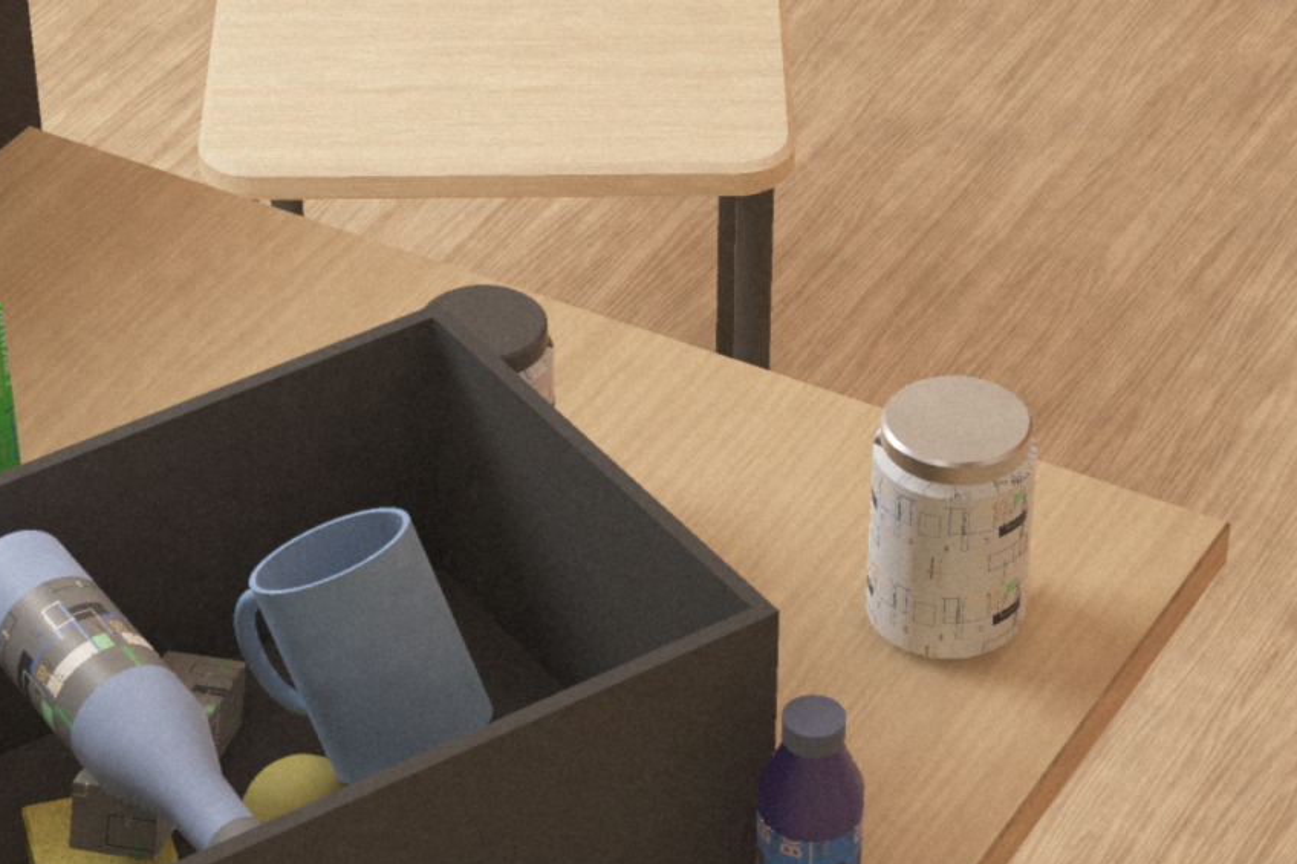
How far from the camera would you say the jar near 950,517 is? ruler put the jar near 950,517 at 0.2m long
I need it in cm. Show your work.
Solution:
Actual size ≈ 20.0 cm (as stated)
Edge pixels: (945, 658), (958, 376)
Size in pixels = √((958 − 945)² + (658 − 376)²) = 282 px
Focal length ≈ 4120 px
Depth = focal length × actual size ÷ size in pixels = 4120 × 20.0 ÷ 282 = 292.2 cm
